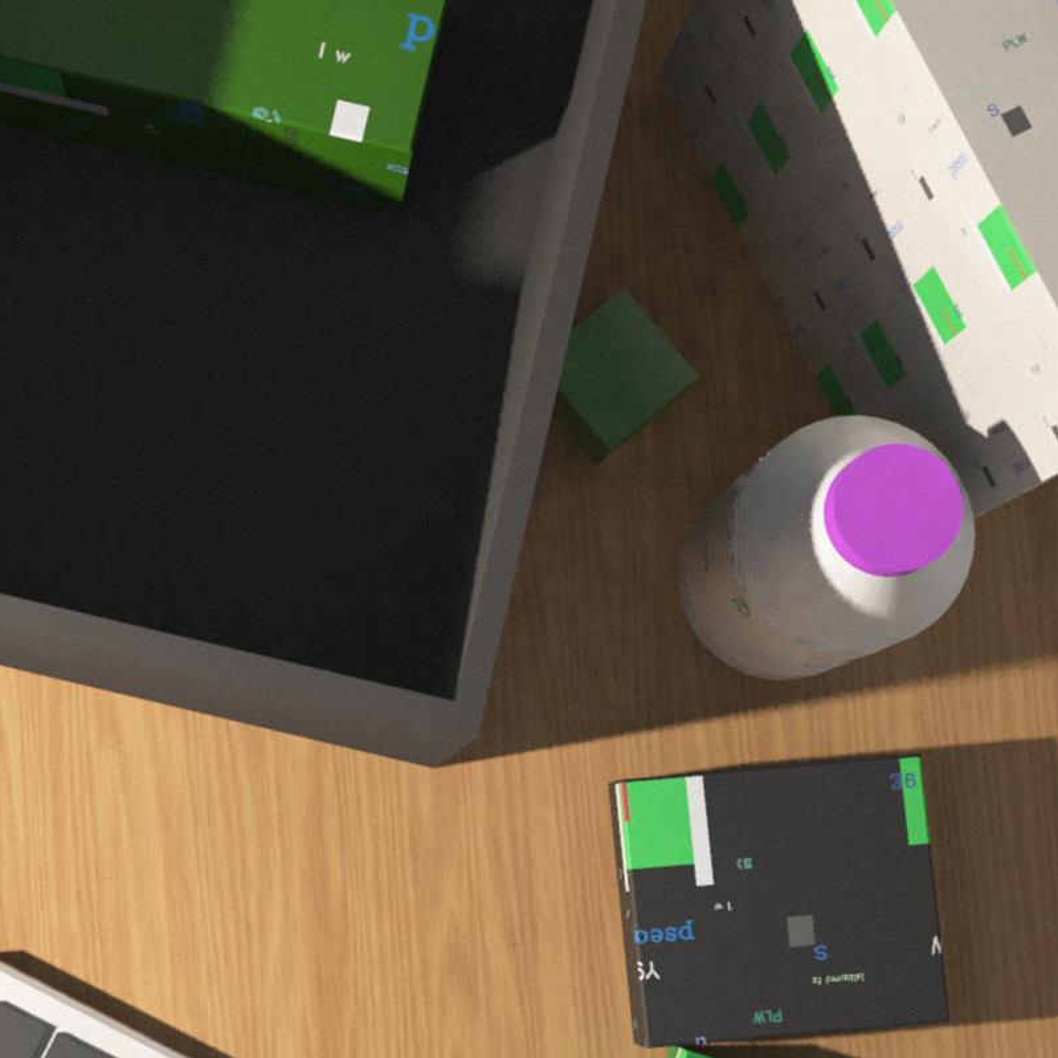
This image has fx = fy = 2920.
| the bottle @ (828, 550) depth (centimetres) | 70 |
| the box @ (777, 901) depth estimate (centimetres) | 79 |
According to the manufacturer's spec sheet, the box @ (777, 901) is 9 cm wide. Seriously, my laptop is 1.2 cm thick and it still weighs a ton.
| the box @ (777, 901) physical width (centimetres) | 9 |
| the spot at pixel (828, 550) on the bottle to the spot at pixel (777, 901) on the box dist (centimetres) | 14 |
